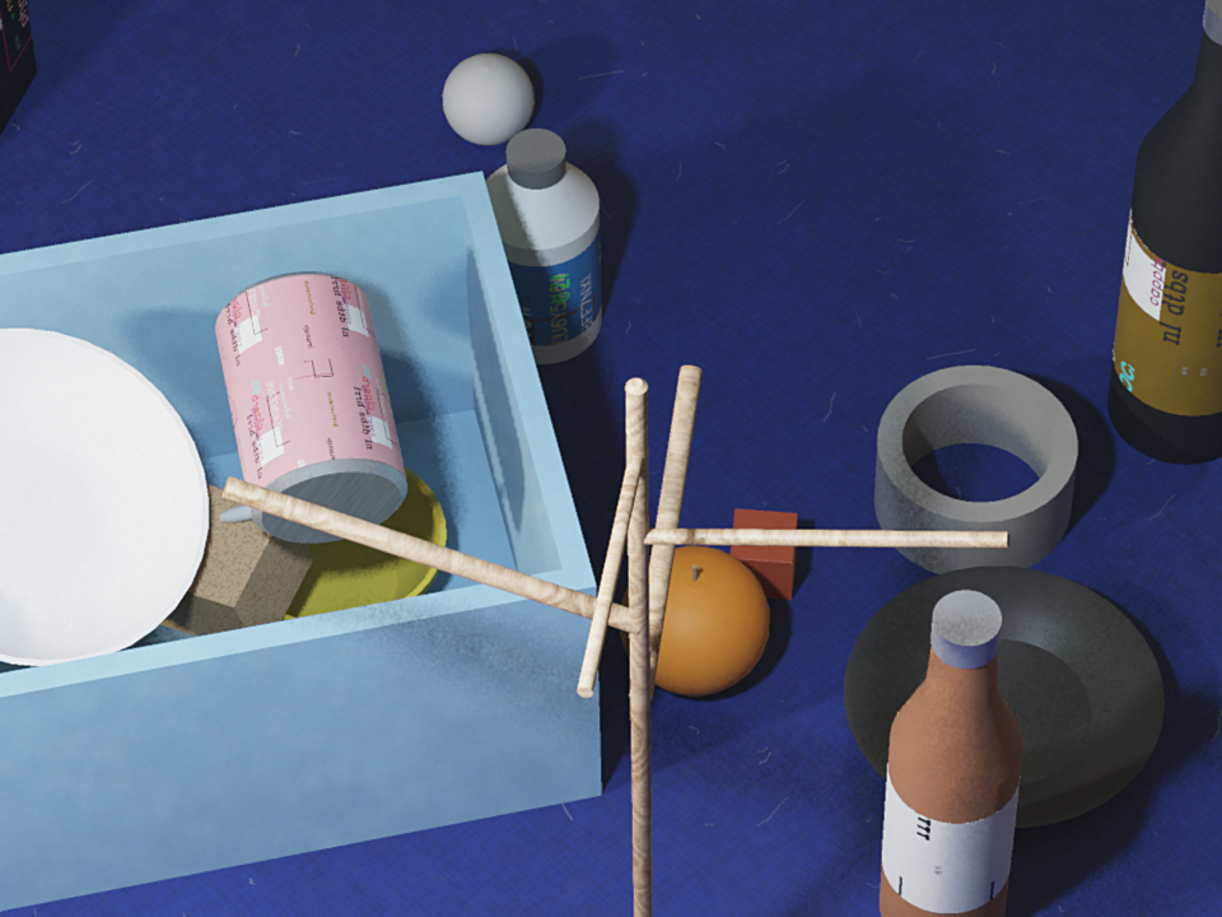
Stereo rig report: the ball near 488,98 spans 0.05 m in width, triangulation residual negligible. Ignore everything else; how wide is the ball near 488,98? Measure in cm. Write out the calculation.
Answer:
Real size = 5.0 cm (given)
No estimate is needed, so the answer is 5.0 cm.
